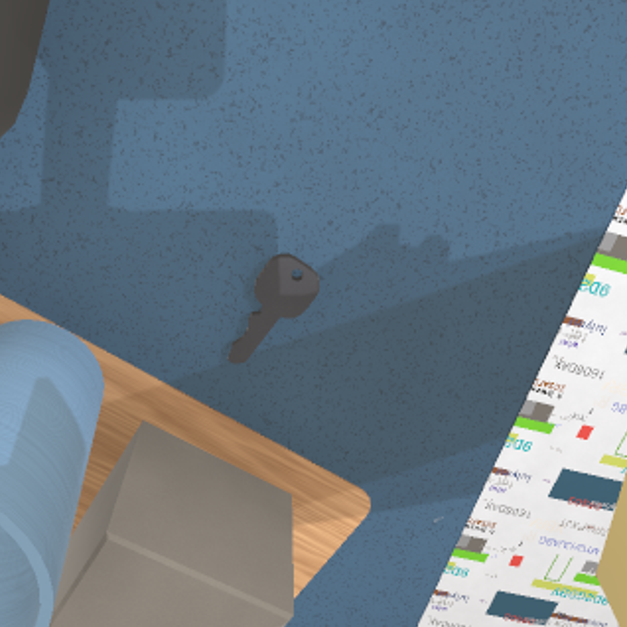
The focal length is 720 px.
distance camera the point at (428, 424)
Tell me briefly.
Depth: 26.2 centimeters.
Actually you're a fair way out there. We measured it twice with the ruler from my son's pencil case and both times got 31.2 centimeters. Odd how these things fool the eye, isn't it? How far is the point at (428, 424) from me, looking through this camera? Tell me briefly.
Depth: 31.2 centimeters.
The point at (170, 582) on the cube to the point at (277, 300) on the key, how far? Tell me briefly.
It comes to 11.1 centimeters.
